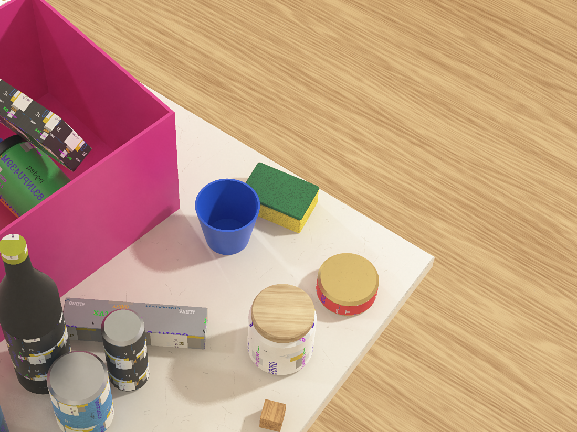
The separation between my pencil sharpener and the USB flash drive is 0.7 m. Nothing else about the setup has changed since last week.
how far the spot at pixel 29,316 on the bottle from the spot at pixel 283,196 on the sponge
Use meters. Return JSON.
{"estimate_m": 0.4}
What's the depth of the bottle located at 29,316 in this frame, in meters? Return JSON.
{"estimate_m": 1.4}
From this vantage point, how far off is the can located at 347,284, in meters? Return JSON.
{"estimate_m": 1.7}
